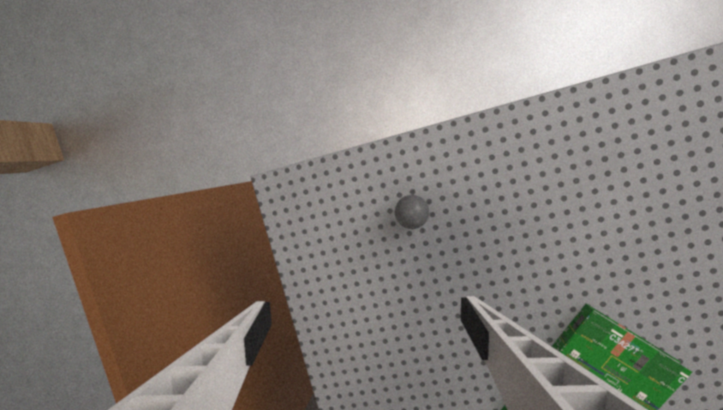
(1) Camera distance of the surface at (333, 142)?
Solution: 1410 mm
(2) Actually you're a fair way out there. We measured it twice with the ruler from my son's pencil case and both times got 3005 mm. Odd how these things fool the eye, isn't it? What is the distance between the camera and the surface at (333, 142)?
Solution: 3005 mm
